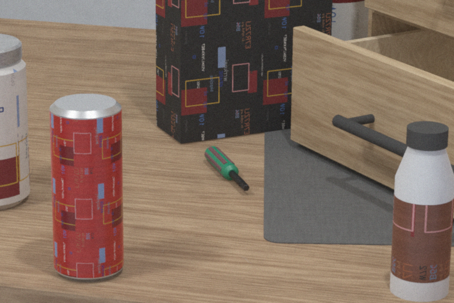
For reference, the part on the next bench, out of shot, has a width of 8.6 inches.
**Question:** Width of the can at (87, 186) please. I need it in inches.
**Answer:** about 2.1 inches

